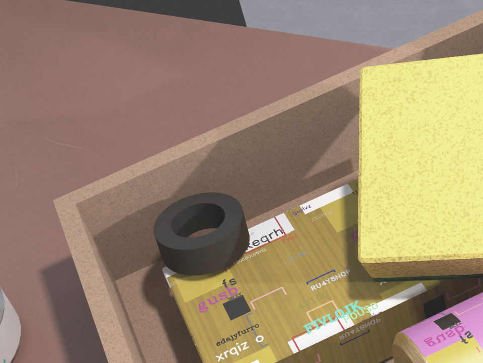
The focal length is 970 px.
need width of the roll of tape 5.2 cm
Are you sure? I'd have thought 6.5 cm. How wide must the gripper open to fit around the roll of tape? 5.2 cm
